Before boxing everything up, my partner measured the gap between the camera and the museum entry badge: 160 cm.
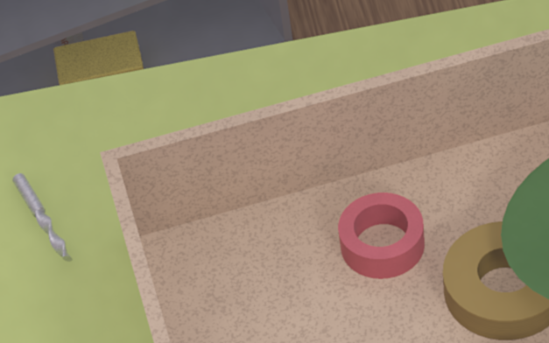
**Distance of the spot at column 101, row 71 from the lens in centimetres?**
208.8 cm

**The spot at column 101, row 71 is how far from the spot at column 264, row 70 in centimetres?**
101 cm

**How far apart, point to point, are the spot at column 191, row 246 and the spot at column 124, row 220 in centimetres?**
8.4 cm

